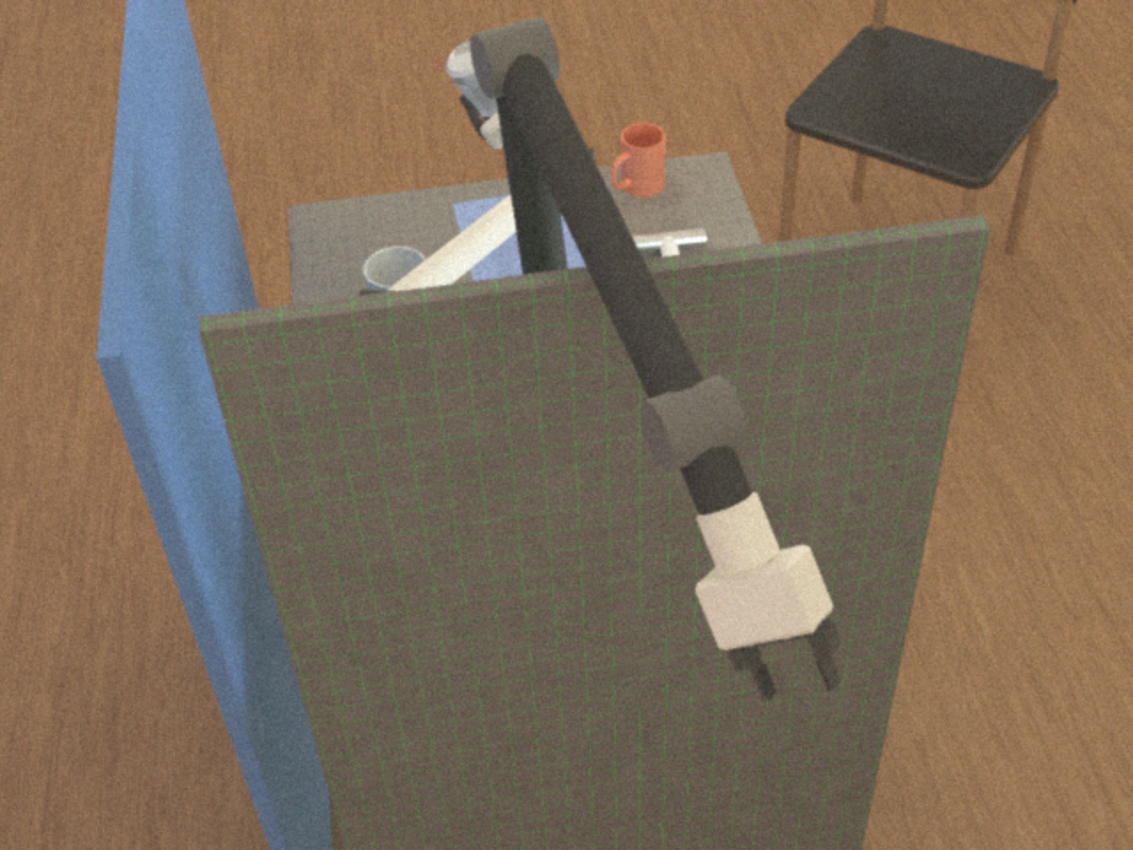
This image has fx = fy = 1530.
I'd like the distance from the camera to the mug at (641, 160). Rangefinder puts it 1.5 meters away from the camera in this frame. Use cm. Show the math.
Depth = 150.0 cm (from the question)
So the depth is 150.0 cm.
